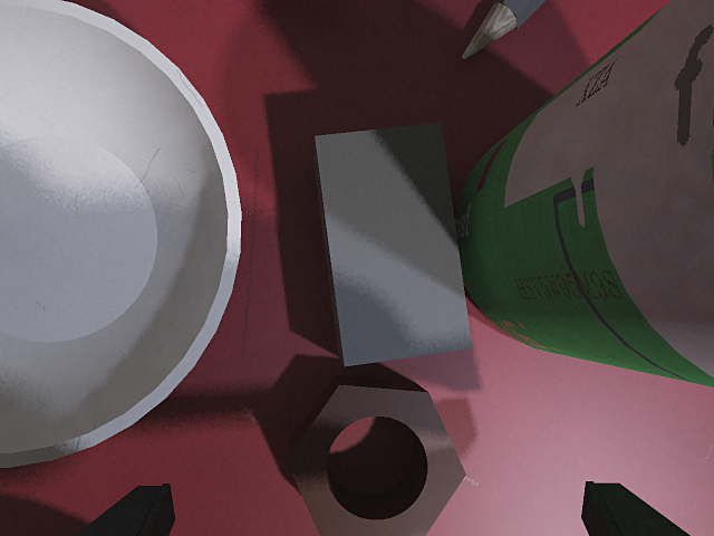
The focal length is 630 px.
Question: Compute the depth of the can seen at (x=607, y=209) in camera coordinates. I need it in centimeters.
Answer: around 8.7 centimeters

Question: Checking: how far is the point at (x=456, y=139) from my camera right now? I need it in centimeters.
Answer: around 18.1 centimeters

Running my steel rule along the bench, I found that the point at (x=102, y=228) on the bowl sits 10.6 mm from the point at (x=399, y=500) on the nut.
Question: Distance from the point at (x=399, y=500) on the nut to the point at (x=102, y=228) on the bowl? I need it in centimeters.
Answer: It looks closer to 10.6 centimeters, so I'd double-check that 10.6 mm.

